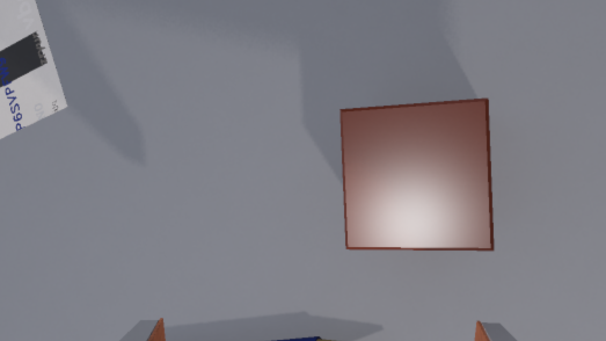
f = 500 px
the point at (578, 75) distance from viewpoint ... 17cm
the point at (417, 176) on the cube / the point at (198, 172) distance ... 10.6cm
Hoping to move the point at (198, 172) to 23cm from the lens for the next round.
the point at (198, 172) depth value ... 21.8cm
